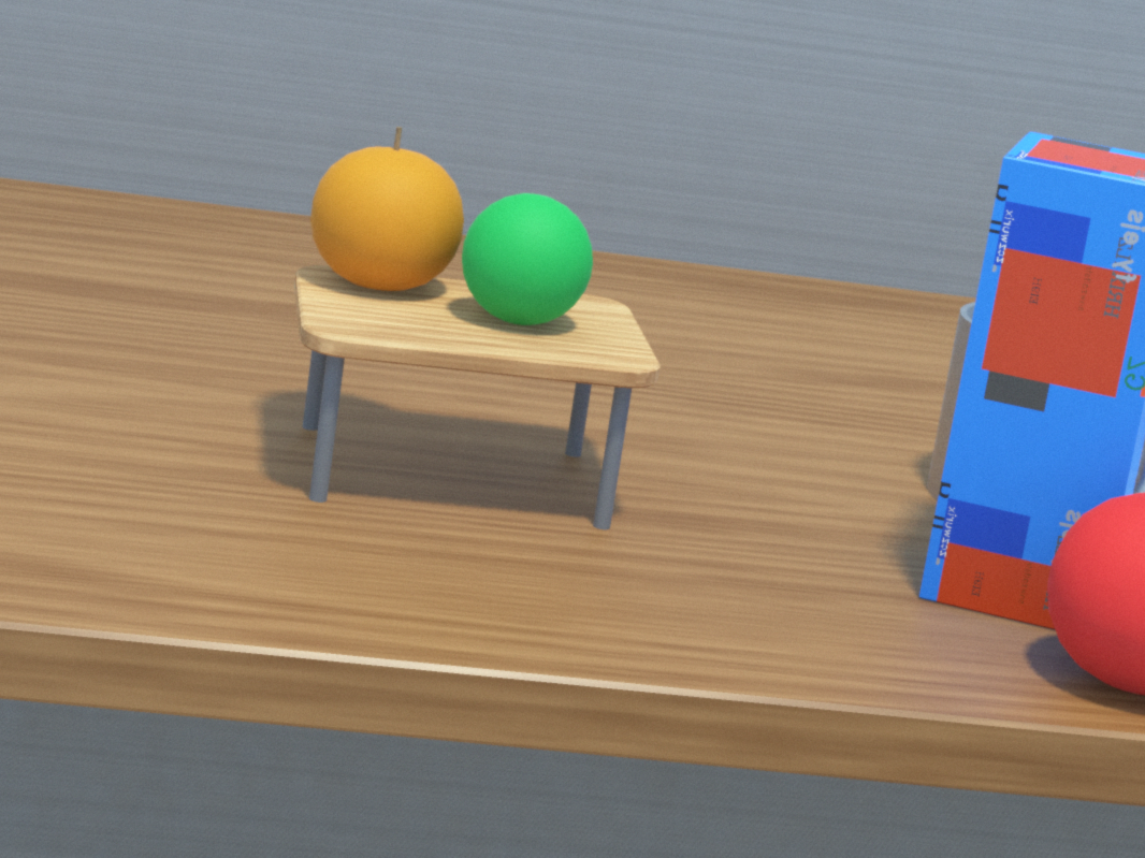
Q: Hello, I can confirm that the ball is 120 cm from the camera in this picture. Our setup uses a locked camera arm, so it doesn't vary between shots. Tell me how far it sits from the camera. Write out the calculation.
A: Distance = 120.0 cm (given)
So the depth is 120.0 cm.
